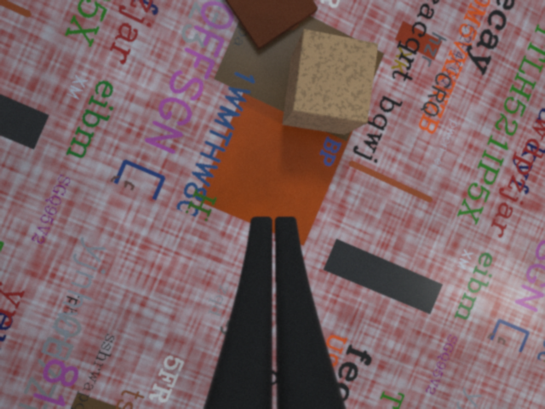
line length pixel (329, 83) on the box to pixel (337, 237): 5.5 inches
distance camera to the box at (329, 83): 10.8 inches
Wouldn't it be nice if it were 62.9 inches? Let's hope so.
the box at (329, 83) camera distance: 10.8 inches
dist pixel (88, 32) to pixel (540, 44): 16.8 inches
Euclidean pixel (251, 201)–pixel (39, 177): 7.2 inches
